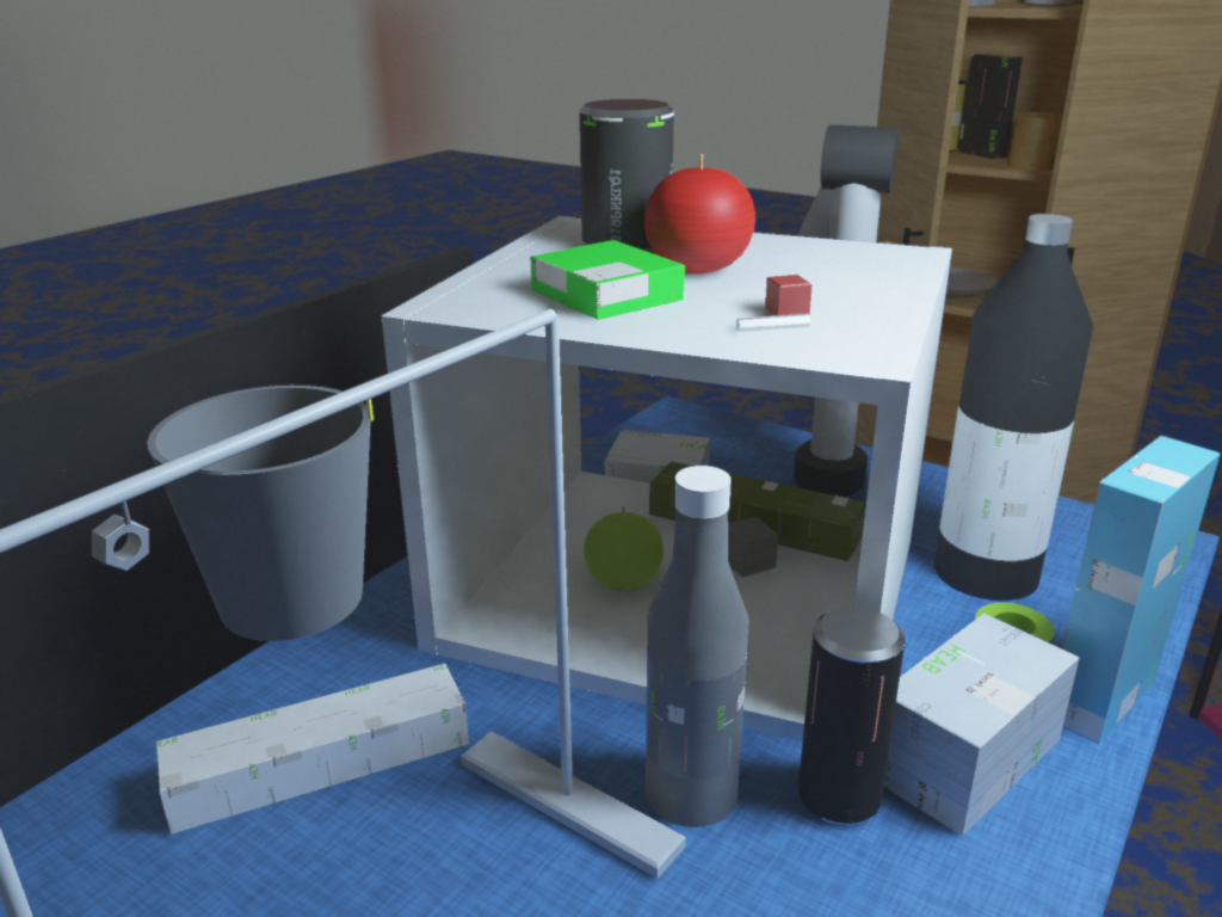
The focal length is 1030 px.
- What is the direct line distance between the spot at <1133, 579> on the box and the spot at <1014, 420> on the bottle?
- 17.8 cm
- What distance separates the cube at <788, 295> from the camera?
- 67.3 cm
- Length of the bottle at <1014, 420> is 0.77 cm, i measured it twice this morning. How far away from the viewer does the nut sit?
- 35.3 cm
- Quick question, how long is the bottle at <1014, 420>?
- 0.77 cm can't be right. It looks like about 31.6 cm.
